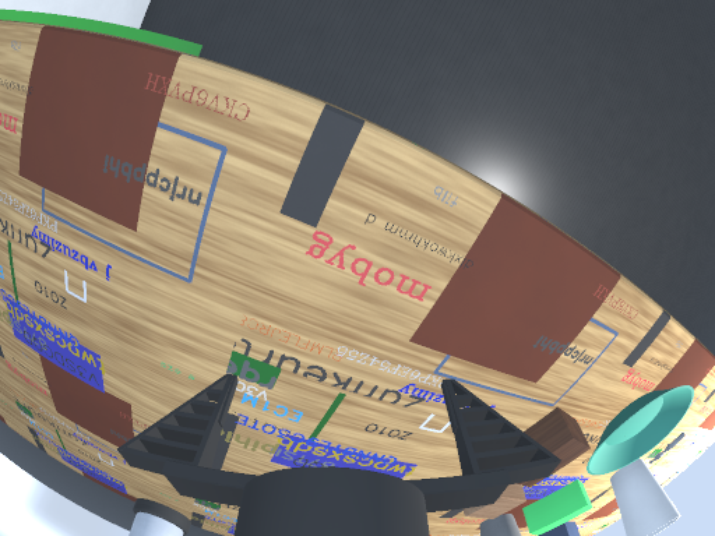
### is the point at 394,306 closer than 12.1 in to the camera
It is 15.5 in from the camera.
no

